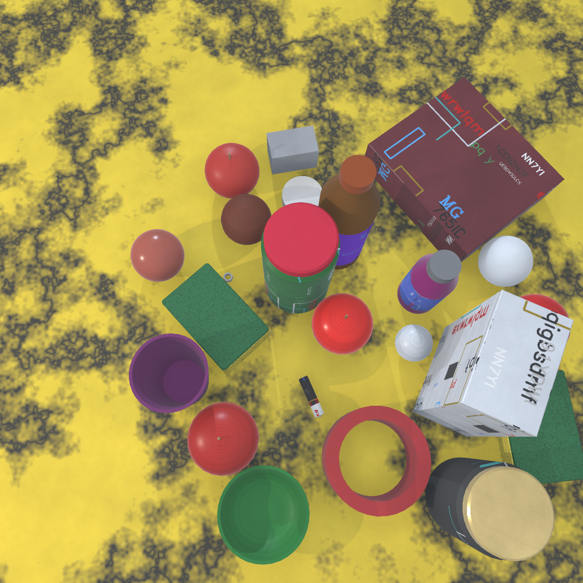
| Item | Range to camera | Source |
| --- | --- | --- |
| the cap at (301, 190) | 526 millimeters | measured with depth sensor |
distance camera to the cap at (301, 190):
526 millimeters.
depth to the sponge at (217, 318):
470 millimeters.
